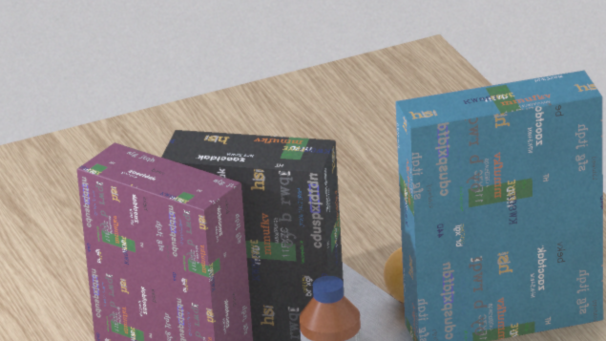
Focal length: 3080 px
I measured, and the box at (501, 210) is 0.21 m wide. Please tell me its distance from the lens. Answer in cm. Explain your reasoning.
Physical size = 21.0 cm (your figure)
Opposite edges: (401, 216), (602, 207)
Size in pixels = sqrt((602 - 401)^2 + (216 - 207)^2) = 201 px
Depth = focal length * physical size / size in pixels = 3080 * 21.0 / 201 = 321.8 cm
